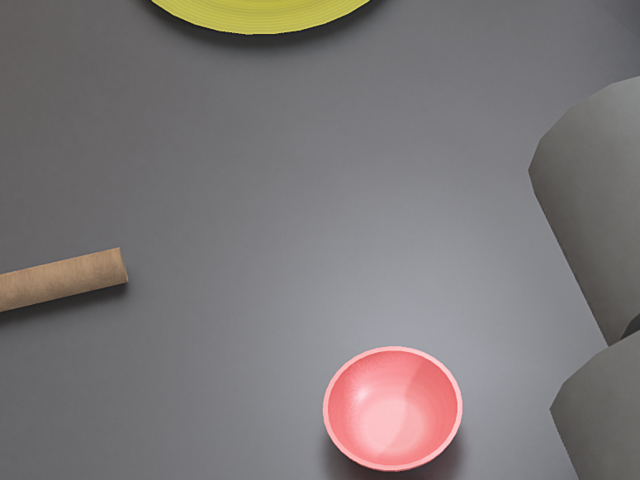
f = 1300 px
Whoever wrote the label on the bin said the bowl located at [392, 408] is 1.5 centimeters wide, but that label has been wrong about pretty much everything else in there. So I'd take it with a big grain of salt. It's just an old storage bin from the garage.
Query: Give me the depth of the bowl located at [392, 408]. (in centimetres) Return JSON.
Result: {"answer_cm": 85.1}
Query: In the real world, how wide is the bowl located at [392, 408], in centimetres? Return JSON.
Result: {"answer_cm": 8.4}
